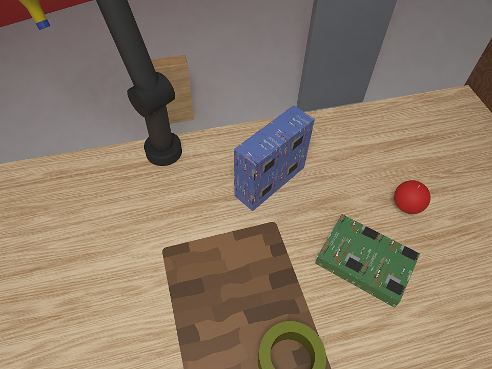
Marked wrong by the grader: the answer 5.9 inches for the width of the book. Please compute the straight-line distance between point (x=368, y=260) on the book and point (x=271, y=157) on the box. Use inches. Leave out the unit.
11.1
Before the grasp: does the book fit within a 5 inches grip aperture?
nope
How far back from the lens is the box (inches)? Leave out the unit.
32
